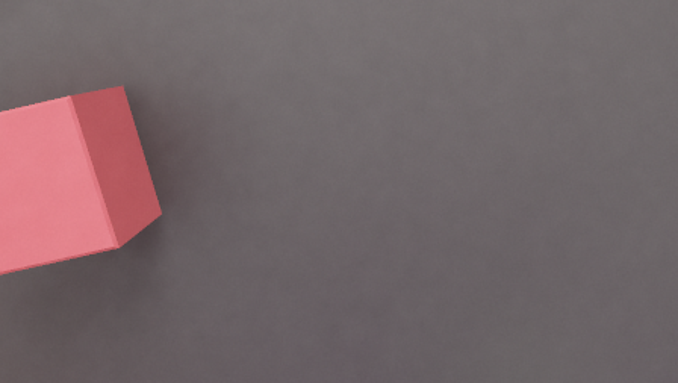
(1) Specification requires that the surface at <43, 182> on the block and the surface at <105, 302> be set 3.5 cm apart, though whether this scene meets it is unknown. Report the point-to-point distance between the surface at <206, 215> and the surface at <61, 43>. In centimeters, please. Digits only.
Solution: 8.4
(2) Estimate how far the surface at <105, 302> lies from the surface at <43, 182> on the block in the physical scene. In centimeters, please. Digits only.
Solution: 7.8
